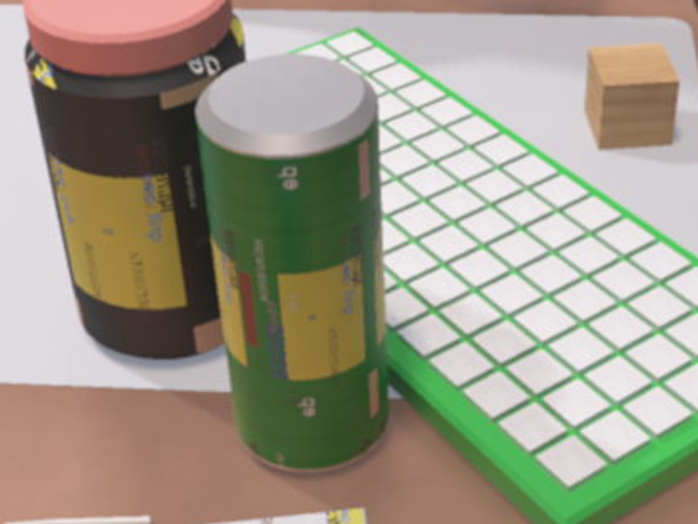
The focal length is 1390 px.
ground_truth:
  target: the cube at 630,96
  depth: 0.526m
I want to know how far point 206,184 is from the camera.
0.364m

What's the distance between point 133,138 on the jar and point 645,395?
0.168m

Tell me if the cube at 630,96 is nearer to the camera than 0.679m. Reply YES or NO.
YES

